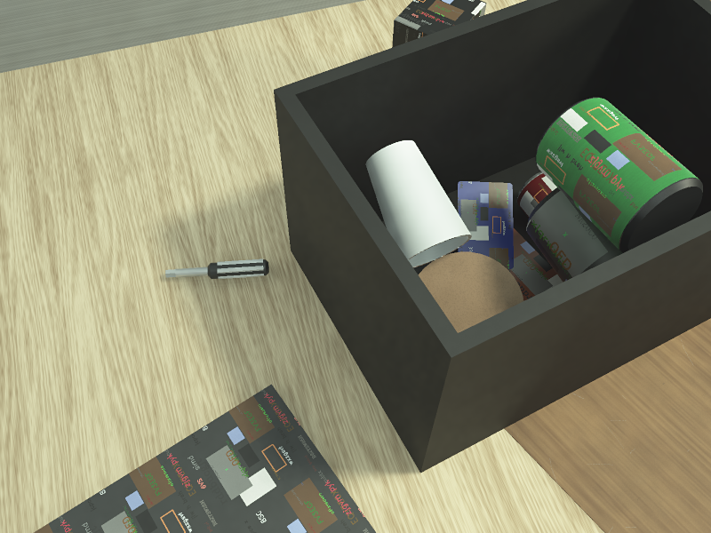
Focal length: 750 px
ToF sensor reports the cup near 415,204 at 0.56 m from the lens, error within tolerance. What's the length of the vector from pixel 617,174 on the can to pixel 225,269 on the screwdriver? ~0.346 m
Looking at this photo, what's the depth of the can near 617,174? ~0.493 m
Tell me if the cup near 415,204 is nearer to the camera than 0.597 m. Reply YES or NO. YES
